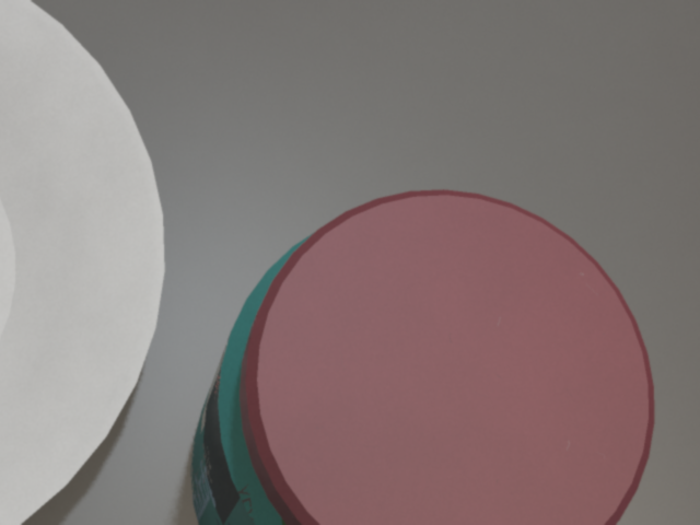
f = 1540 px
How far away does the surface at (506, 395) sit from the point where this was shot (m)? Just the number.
0.3
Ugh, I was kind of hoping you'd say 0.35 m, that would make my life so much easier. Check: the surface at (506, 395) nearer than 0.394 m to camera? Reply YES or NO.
YES
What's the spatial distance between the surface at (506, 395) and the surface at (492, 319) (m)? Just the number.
0.015
